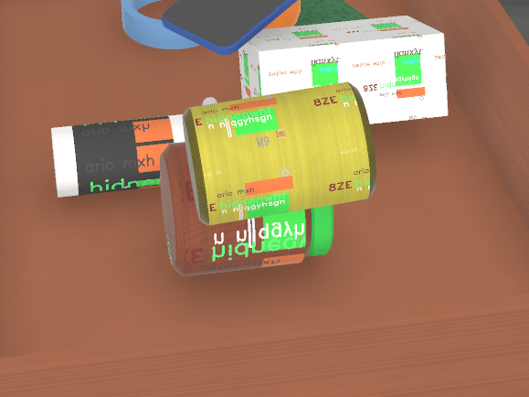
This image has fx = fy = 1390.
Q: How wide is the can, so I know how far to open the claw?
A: About 0.072 meters.
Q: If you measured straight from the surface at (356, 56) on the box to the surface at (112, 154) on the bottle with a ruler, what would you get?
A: About 0.193 meters.
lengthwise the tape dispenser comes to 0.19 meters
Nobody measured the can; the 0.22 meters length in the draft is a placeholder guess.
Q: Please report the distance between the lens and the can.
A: About 0.834 meters.
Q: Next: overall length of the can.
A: About 0.112 meters.
